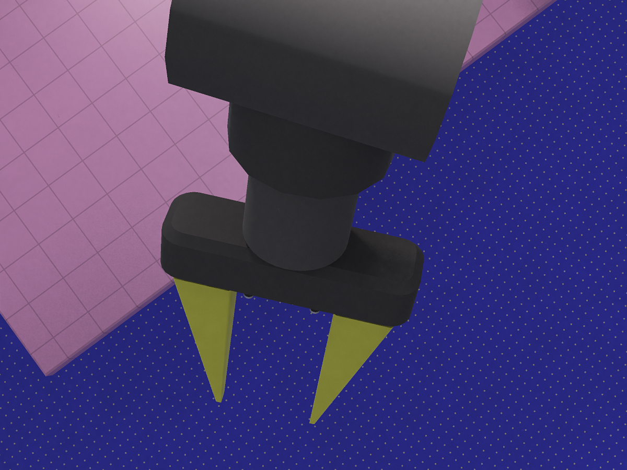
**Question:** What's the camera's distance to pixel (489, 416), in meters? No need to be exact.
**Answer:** Approximately 1.61 metres

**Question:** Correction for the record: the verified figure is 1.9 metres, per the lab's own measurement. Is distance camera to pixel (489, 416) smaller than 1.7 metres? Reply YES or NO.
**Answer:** NO

